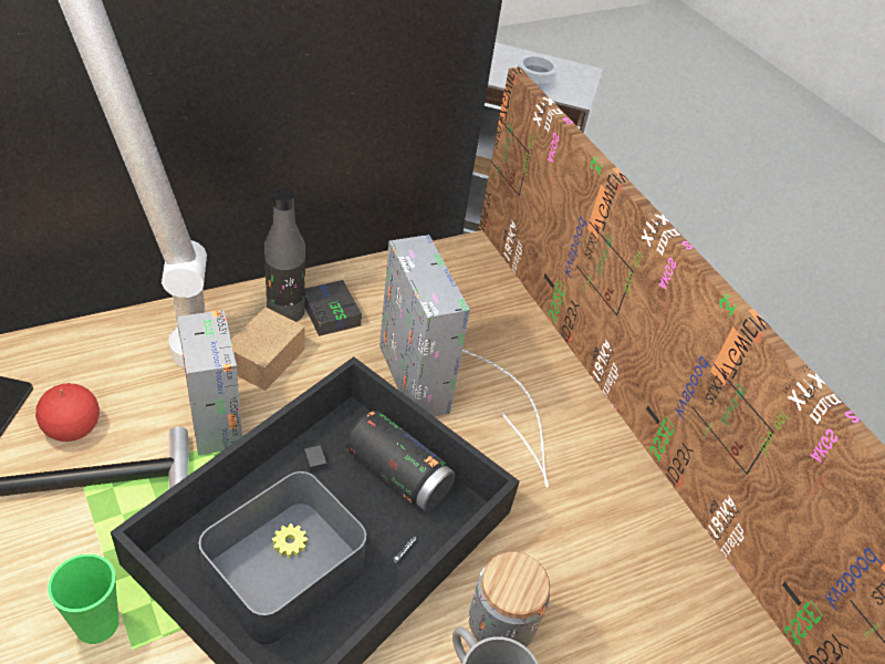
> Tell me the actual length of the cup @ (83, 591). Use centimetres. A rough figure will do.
10 cm.
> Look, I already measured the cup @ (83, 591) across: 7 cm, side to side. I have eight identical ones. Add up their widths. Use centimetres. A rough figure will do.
56 cm.
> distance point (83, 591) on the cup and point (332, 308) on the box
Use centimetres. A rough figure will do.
55 cm.
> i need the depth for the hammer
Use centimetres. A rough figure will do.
111 cm.
